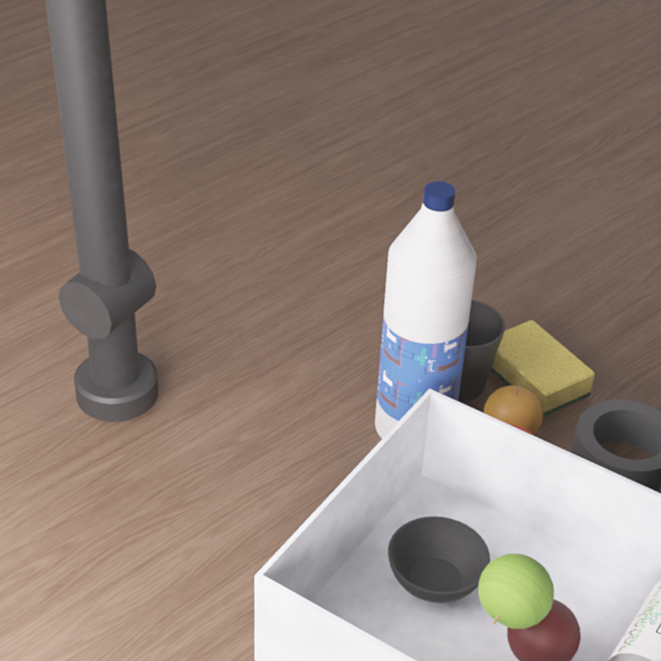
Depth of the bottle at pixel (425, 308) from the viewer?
1.3 m.
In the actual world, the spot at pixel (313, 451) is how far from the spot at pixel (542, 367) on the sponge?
0.28 m.
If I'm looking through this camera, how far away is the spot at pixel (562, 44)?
2.19 m.
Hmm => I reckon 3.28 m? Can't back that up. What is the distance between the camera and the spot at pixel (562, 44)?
2.19 m.
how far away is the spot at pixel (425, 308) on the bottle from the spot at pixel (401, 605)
0.29 m.
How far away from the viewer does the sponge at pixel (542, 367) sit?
1.49 m.
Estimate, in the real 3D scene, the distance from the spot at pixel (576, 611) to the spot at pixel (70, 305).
0.6 m.
